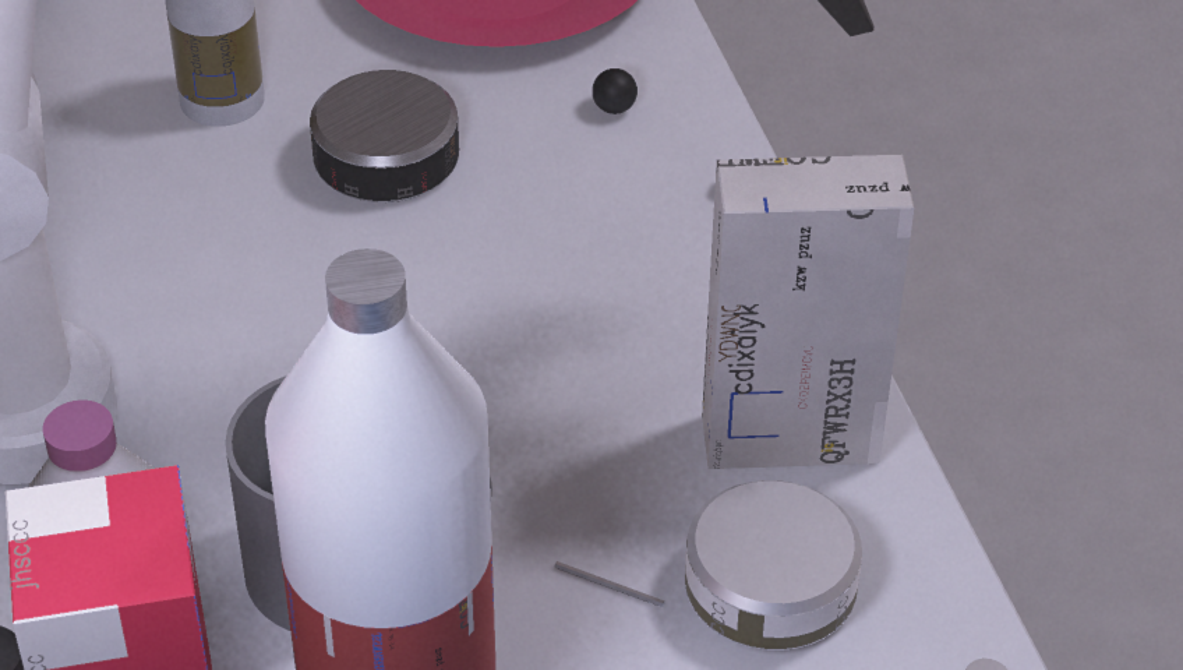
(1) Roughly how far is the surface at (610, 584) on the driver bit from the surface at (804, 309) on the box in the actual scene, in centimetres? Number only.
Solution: 16.6
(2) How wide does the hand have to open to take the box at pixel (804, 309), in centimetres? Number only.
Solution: 9.2
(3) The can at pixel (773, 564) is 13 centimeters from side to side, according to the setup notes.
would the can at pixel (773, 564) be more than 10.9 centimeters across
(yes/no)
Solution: Yes
